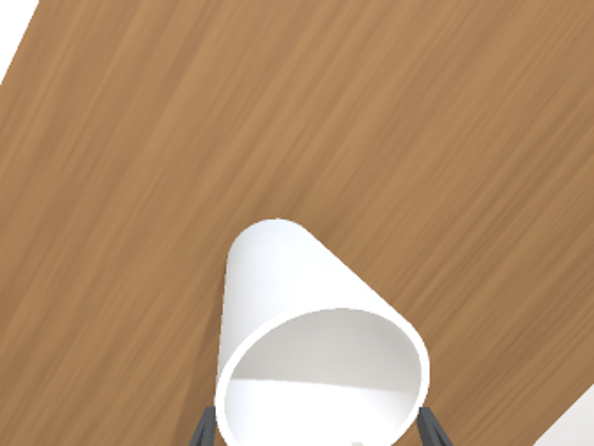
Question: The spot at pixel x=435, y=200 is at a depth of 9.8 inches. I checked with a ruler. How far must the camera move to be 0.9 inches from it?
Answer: Going by the figure you gave, it's 8.9 inches.

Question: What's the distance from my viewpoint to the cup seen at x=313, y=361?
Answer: It's 7.9 inches away.

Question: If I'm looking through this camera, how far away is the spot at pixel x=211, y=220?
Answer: That's 8.8 inches.

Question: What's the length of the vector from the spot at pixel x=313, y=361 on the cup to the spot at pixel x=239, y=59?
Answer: Straight line: 5.6 inches.

